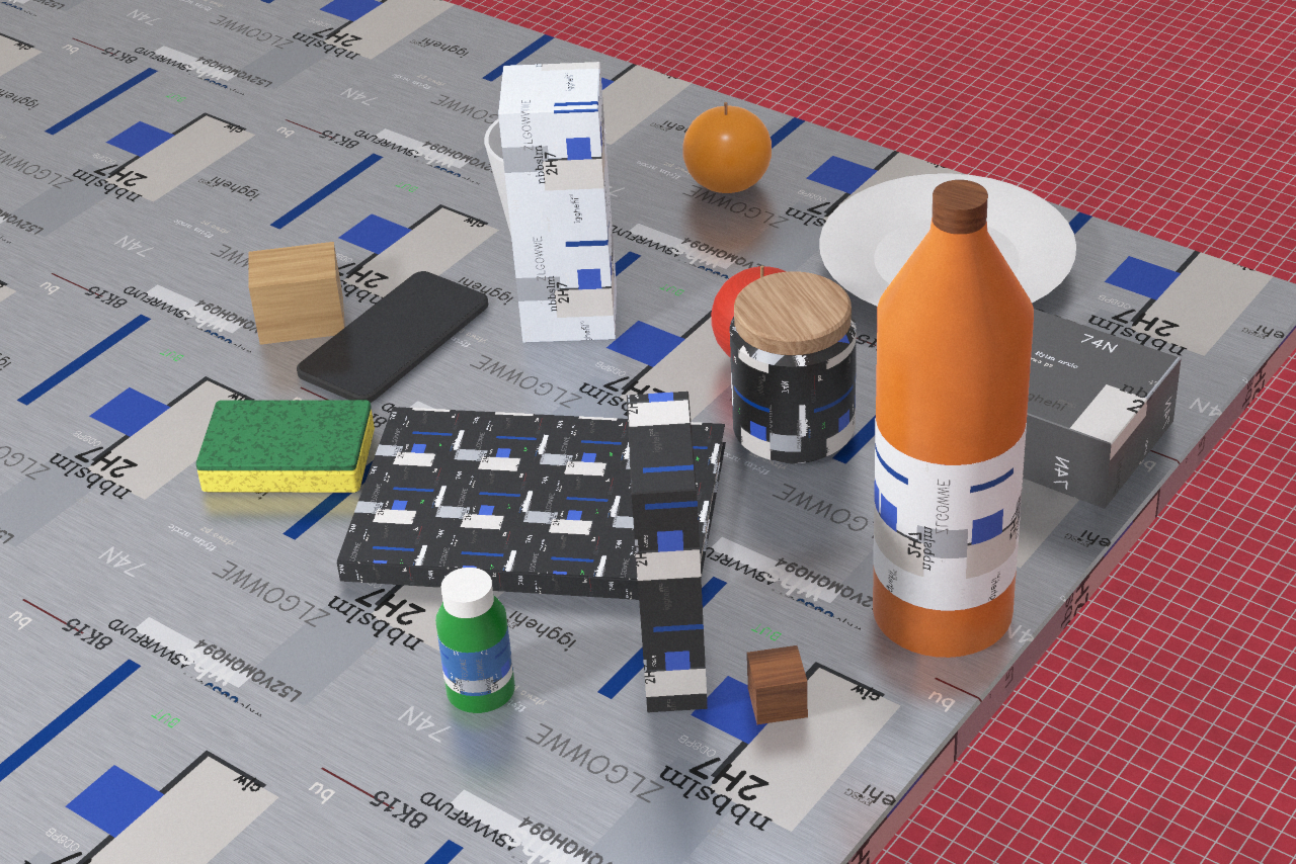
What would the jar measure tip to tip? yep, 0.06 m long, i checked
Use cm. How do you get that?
Actual size ≈ 6.0 cm, as given
No estimate is needed, so the answer is 6.0 cm.
